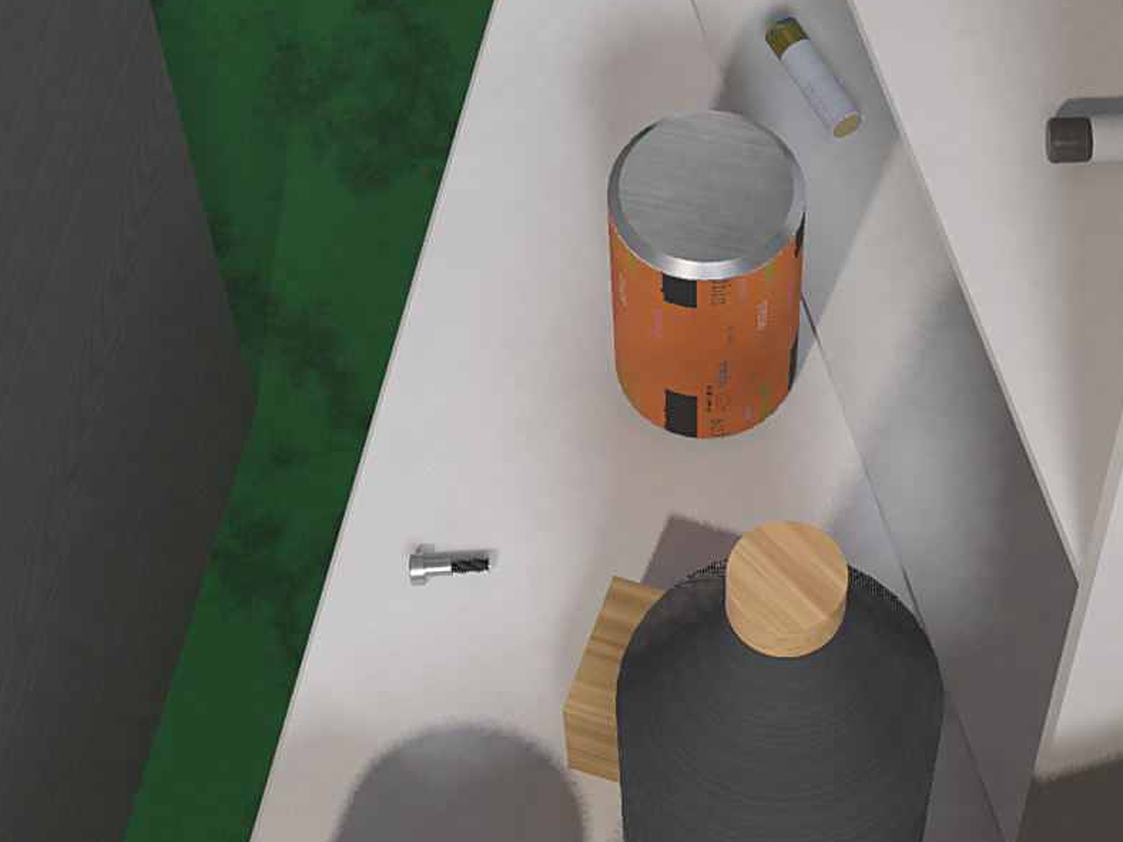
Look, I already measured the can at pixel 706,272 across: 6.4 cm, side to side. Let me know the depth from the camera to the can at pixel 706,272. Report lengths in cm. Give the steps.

Actual span = 6.4 cm (your figure)
Opposite edges: (612, 274), (801, 274)
Span in the image = 801 − 612 = 189 px
Focal length ≈ 3220 px
Depth = focal length × actual span ÷ span in the image = 3220 × 6.4 ÷ 189 = 109.0 cm
